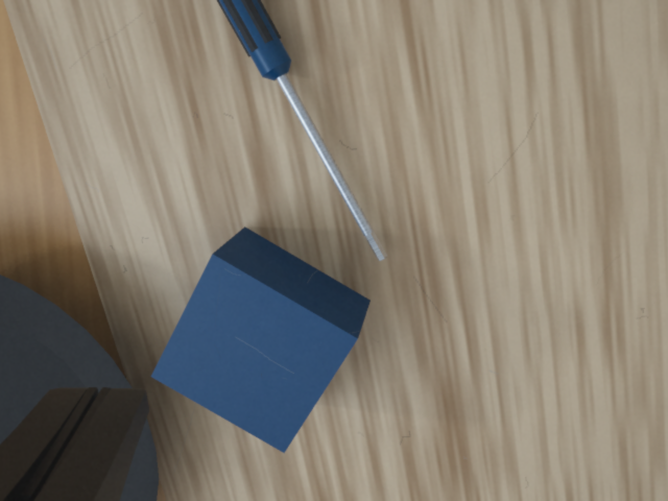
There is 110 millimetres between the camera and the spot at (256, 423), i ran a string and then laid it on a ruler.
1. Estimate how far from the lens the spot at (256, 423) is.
110 millimetres.
